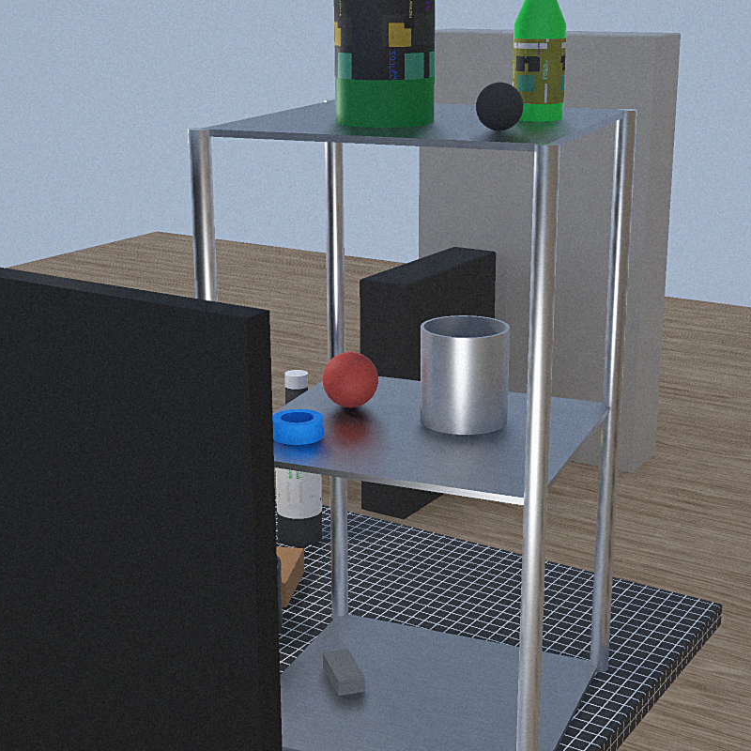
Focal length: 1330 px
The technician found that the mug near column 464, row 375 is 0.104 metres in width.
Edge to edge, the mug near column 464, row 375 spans 0.104 metres.
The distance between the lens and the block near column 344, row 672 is 1.737 metres.
